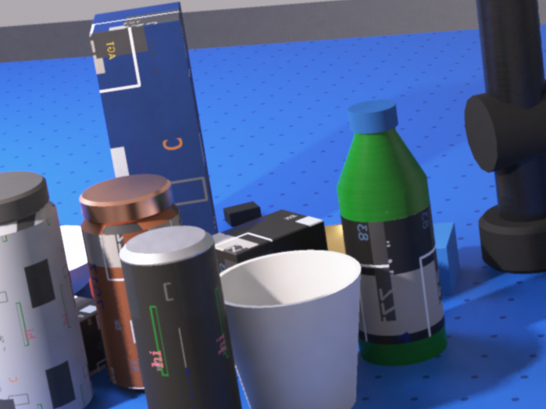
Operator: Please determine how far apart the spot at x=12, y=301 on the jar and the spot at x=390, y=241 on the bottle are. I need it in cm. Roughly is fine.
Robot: 23 cm
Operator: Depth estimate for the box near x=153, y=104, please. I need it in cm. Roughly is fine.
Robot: 119 cm
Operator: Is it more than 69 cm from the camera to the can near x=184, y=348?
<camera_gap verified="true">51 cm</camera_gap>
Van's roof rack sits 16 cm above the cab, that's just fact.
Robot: no
